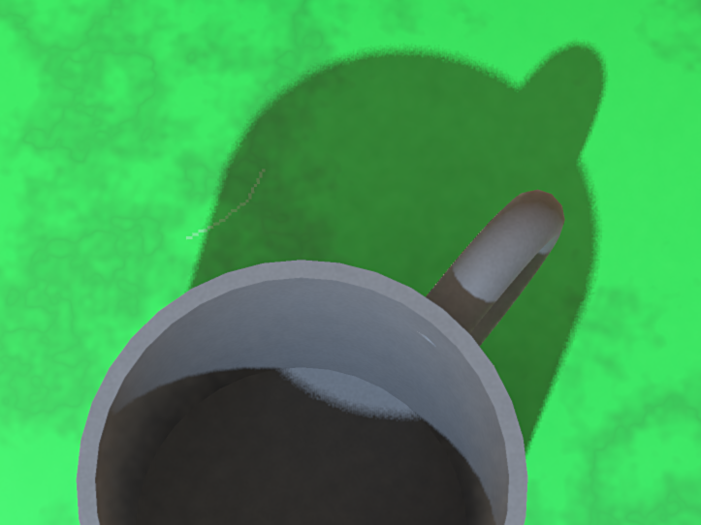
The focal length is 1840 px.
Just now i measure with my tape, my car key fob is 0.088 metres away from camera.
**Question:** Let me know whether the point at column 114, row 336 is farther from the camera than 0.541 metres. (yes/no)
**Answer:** No.

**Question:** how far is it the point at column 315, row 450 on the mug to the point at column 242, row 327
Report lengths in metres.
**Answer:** 0.049 metres.

